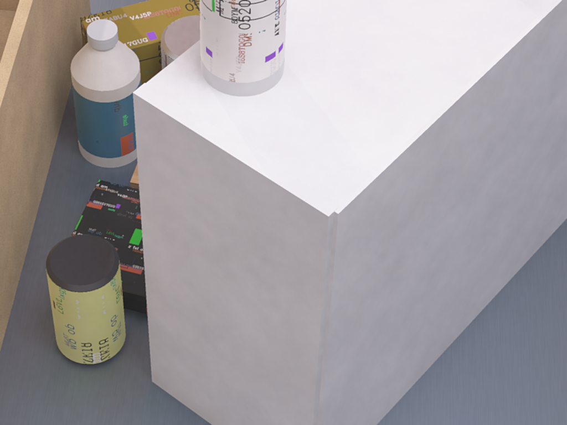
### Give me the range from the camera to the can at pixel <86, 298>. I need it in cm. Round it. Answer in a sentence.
Along the camera's viewing axis, the can at pixel <86, 298> is 143 cm out.

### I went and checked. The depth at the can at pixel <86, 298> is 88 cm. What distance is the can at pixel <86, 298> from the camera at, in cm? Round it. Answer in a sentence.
The can at pixel <86, 298> is at a depth of 88 cm.

